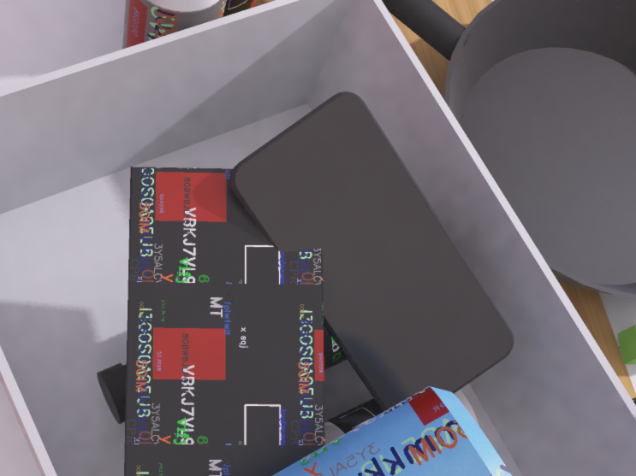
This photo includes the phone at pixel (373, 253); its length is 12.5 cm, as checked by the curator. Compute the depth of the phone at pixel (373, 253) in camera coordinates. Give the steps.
Real span = 12.5 cm, as given
Opposite edges: (286, 129), (462, 387)
Span in pixels = sqrt((462 - 286)^2 + (387 - 129)^2) = 312 px
Focal length ≈ 830 px
Distance from the camera = focal length * real span / span in pixels = 830 * 12.5 / 312 = 33.3 cm
